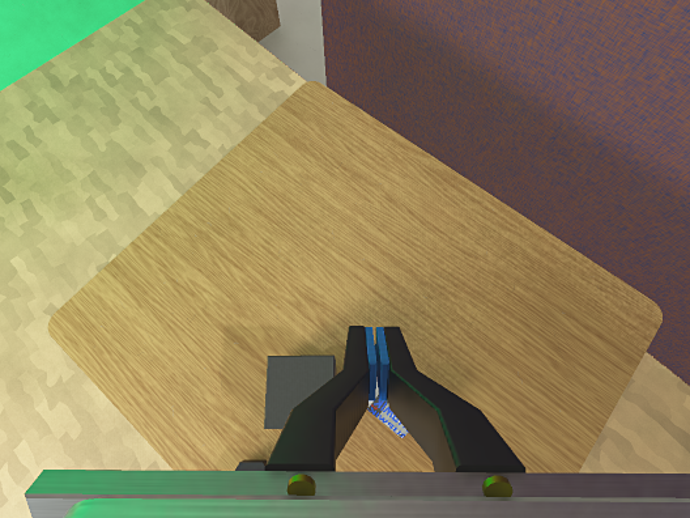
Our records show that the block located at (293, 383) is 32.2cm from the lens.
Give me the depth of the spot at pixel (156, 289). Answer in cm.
40.2cm

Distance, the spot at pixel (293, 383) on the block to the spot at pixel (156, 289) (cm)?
17.7cm

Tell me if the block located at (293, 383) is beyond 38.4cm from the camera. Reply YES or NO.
NO

